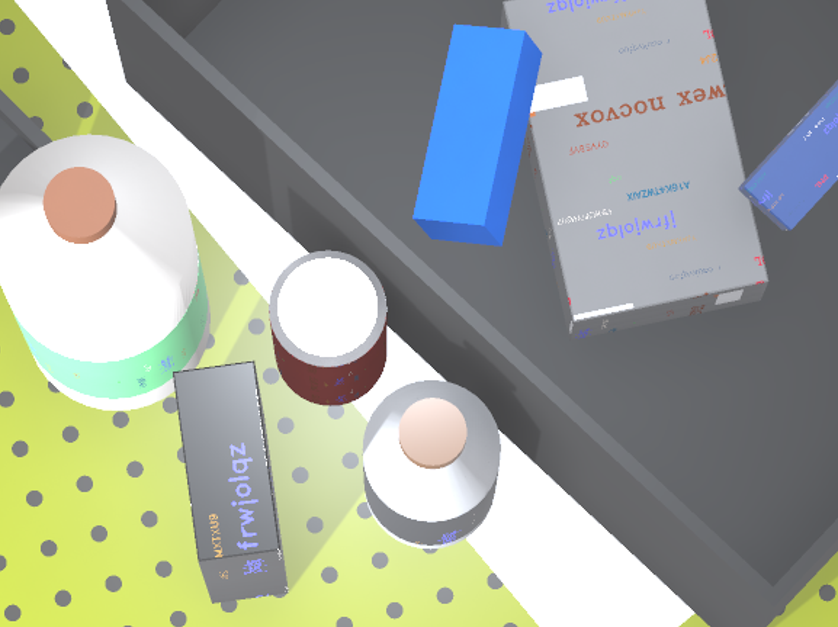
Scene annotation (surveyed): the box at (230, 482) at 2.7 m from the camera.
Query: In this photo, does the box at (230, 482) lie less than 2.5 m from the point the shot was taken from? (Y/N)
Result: N
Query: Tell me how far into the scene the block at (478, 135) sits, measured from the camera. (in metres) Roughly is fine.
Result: 2.8 m
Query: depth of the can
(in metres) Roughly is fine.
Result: 2.8 m
